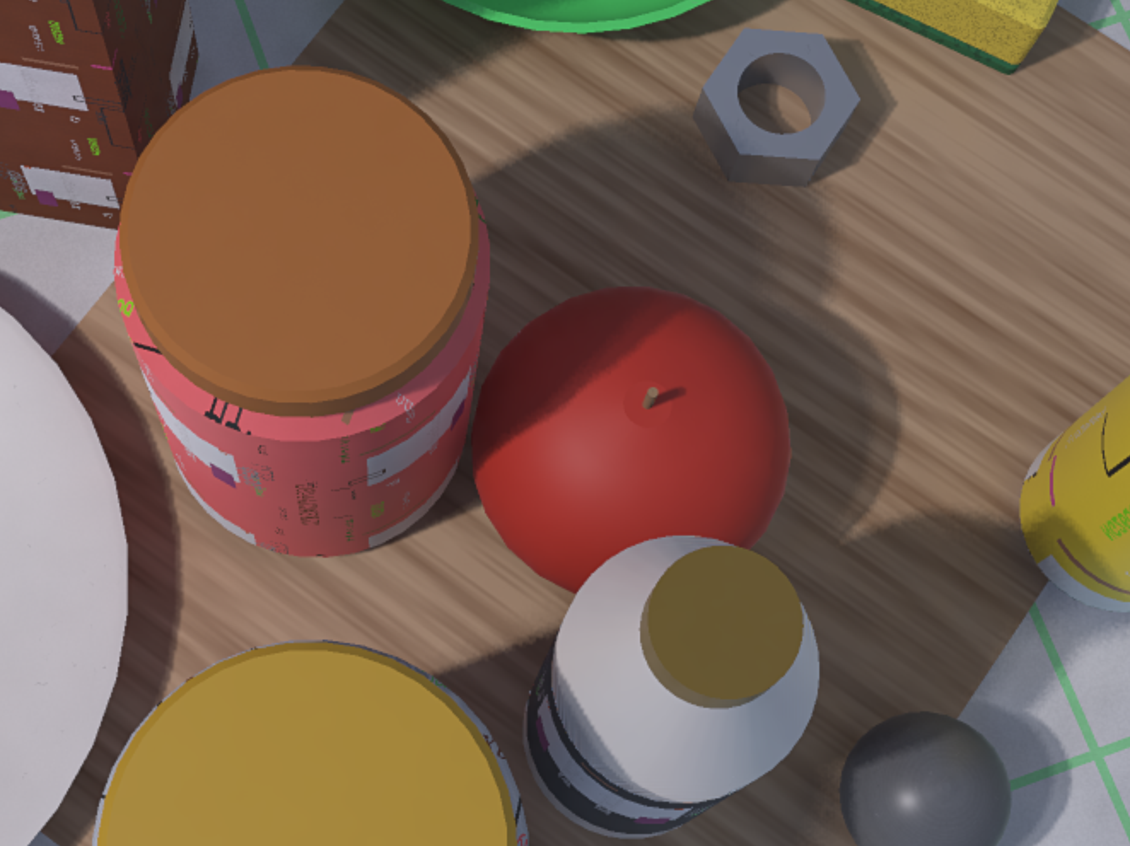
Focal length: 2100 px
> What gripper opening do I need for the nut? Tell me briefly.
Roughly 3.9 cm.
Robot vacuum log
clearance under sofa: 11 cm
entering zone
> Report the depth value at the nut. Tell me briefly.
60.2 cm or so.
